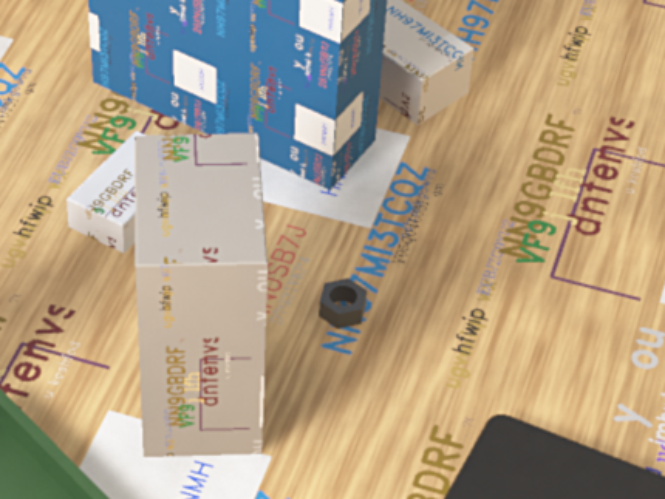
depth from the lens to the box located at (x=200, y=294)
About 100 centimeters.
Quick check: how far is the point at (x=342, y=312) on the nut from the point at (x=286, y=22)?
About 17 centimeters.
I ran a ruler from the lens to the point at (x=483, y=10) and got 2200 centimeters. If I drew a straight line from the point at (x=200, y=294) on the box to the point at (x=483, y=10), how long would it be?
About 45 centimeters.
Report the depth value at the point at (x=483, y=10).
2200 centimeters can't be right. It looks like about 138 centimeters.
